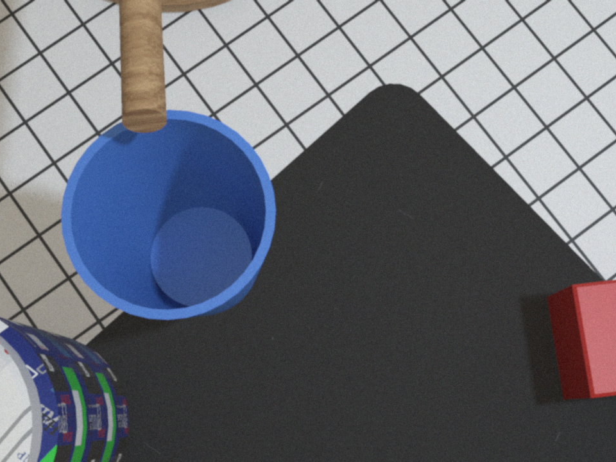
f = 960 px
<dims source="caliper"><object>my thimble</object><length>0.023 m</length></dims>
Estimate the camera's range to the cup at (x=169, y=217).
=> Roughly 0.381 m.
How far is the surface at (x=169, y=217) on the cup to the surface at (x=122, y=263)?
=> Roughly 0.046 m.
